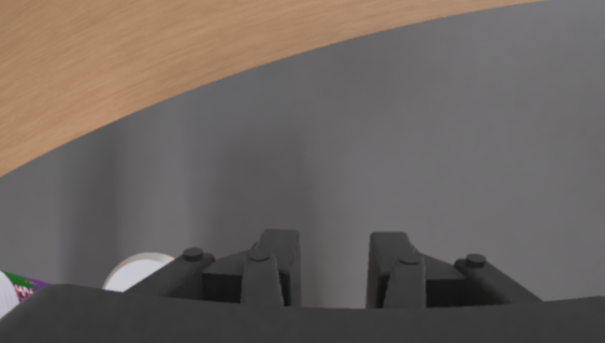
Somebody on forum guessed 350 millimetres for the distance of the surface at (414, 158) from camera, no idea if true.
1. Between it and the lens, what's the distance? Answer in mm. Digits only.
305
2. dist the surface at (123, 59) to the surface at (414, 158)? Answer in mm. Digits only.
1195
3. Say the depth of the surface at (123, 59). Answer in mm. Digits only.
1197
